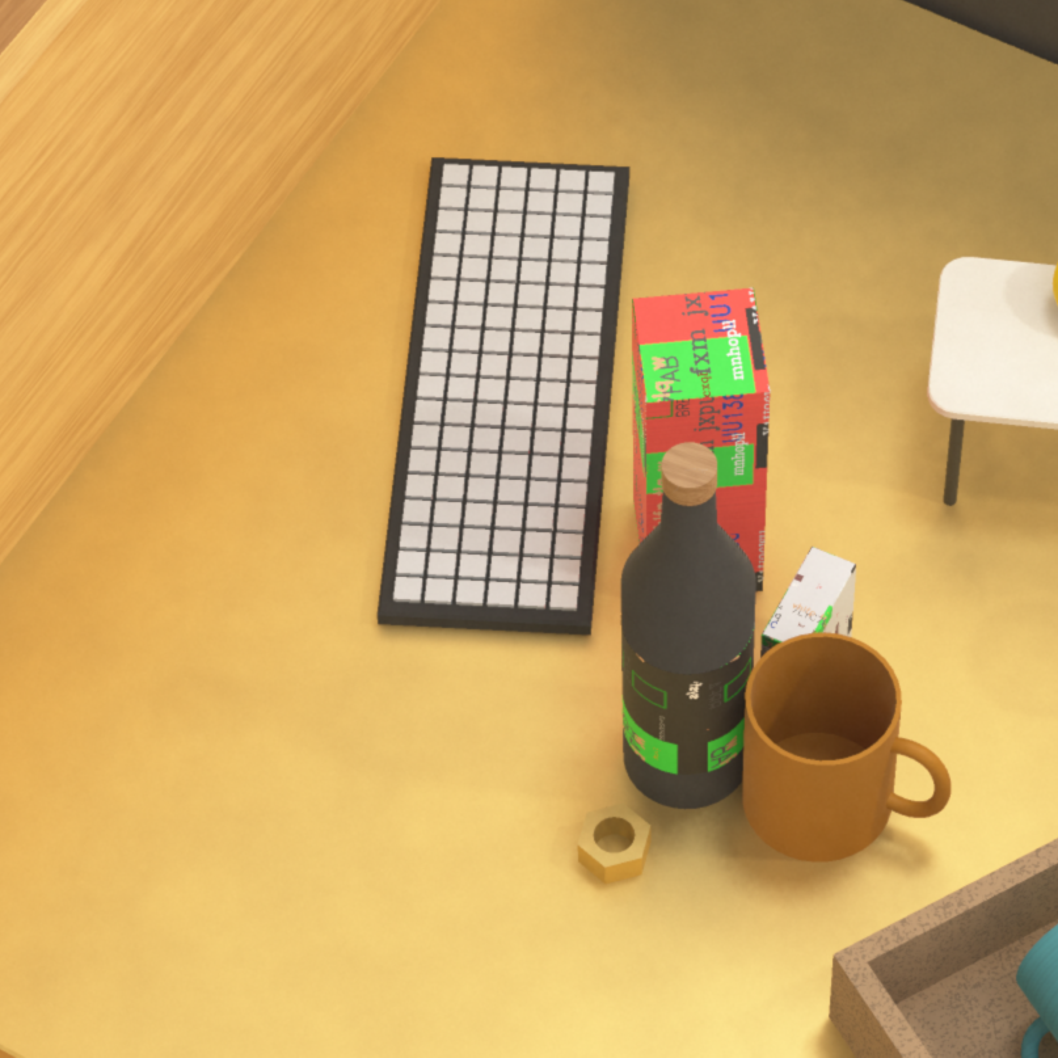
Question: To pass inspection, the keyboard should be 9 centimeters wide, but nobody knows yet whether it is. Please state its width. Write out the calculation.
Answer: Distance ~ 264.5 cm
Endpoints: (404, 387), (610, 404)
Size in the image = sqrt((610 - 404)**2 + (404 - 387)**2) = 207 px
Focal length ~ 4210 px
Actual size = distance * size in the image / focal length = 264.5 * 207 / 4210 = 13.0 cm
